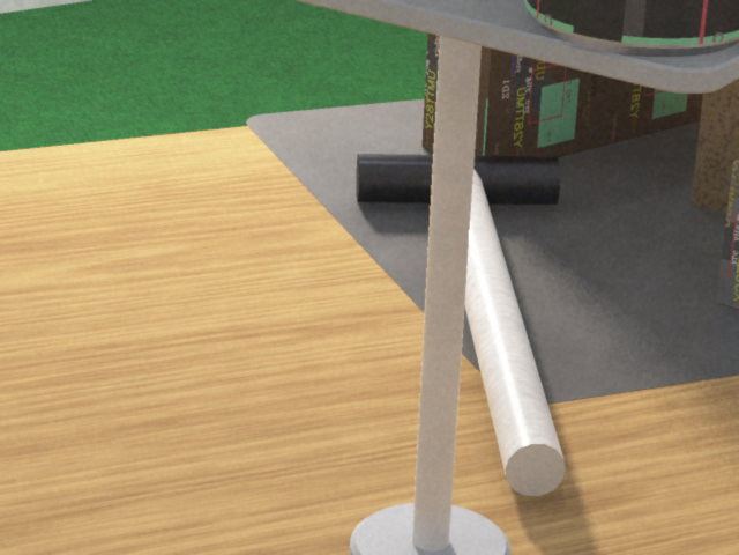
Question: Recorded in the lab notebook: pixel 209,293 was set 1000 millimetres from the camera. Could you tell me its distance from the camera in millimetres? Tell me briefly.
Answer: Using the given value, 1000 millimetres.

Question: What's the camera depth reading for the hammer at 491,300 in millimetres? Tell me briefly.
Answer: 945 millimetres from the camera.

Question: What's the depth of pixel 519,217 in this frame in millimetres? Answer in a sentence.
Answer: That's 1102 millimetres.

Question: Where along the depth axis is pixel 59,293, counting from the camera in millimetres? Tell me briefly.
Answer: 993 millimetres.

